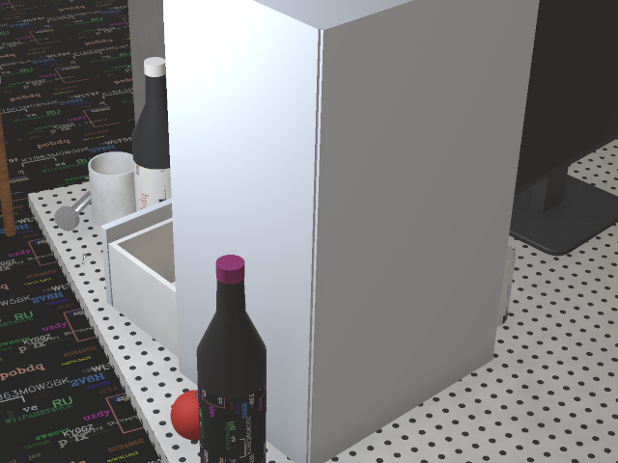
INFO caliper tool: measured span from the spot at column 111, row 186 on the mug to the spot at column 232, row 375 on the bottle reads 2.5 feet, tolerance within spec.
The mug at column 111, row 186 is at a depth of 7.3 feet.
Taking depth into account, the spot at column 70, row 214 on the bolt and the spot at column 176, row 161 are 2 feet apart.
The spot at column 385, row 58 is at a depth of 4.8 feet.
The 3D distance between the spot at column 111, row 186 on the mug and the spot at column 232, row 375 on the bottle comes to 2.5 feet.
